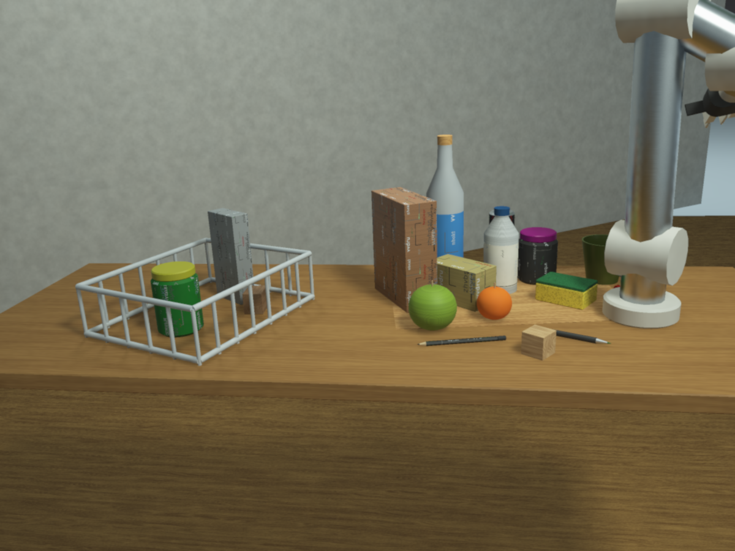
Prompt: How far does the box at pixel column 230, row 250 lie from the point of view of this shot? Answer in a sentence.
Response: The z-distance from the camera to the box at pixel column 230, row 250 is 129.6 cm.

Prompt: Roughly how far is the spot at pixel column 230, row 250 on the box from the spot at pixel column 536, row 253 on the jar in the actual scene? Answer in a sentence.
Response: The Euclidean distance from the spot at pixel column 230, row 250 on the box to the spot at pixel column 536, row 253 on the jar measures 60.5 cm.

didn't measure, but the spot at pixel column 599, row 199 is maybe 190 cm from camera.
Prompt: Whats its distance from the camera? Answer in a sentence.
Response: Seen from the camera, the spot at pixel column 599, row 199 lies at a depth of 537 cm.

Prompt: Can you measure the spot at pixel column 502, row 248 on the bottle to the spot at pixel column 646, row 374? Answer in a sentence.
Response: Going straight from the spot at pixel column 502, row 248 on the bottle to the spot at pixel column 646, row 374 covers 39.5 cm.

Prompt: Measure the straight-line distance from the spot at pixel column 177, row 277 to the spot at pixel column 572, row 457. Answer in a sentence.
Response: A string stretched from the spot at pixel column 177, row 277 to the spot at pixel column 572, row 457 would measure 175 cm.

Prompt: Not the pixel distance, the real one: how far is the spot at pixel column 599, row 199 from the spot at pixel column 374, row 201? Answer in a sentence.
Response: The direct distance between the spot at pixel column 599, row 199 and the spot at pixel column 374, row 201 works out to 448.7 cm.

